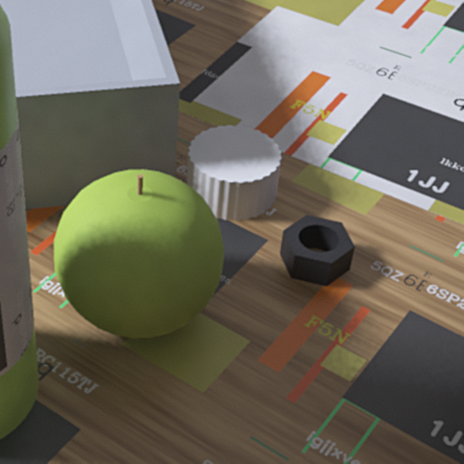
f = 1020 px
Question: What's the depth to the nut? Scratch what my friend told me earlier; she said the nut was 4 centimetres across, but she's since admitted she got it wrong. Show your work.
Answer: True span ≈ 3.6 cm
Edge pixels: (281, 243), (351, 258)
Span in pixels = √((351 - 281)² + (258 - 243)²) = 72 px
Depth = focal length · true span / span in pixels = 1020 · 3.6 / 72 = 51.0 cm
